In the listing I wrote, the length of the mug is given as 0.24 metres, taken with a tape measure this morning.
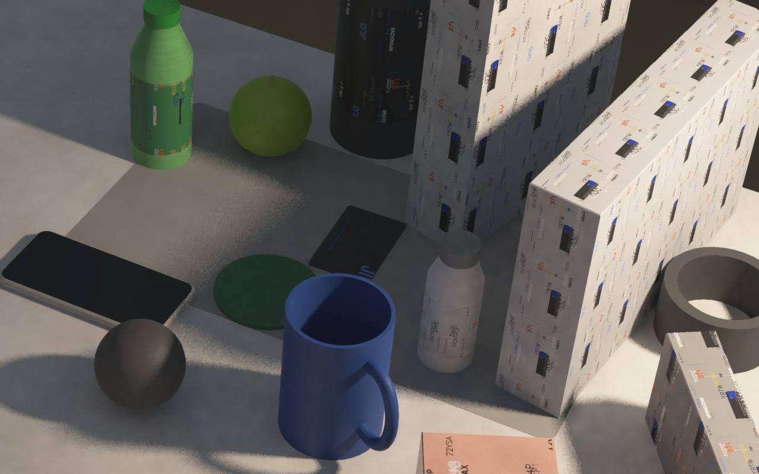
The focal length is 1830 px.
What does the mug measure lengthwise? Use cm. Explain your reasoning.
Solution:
Real size ≈ 24.0 cm (your figure)
Answer: 24.0 cm
